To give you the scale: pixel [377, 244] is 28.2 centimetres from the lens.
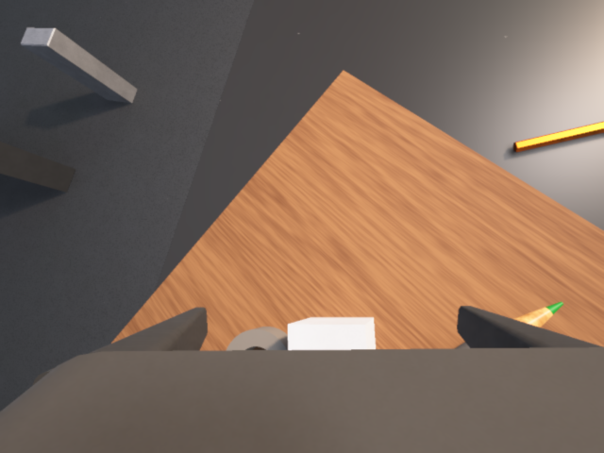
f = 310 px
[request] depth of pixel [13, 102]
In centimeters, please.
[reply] 245.9 centimetres
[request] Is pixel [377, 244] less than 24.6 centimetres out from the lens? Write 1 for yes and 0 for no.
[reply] 0
